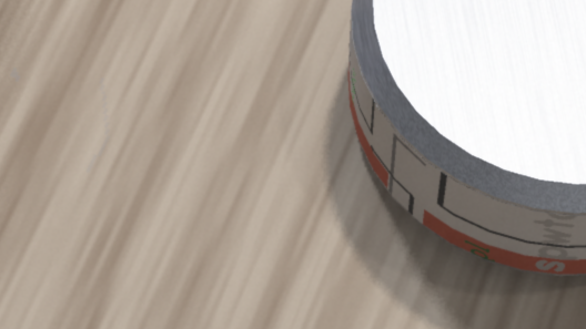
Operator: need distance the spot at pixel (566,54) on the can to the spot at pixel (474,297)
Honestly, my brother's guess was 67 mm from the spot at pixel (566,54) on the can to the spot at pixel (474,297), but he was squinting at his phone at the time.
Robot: about 52 mm
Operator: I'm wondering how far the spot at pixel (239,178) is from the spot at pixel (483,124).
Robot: about 58 mm
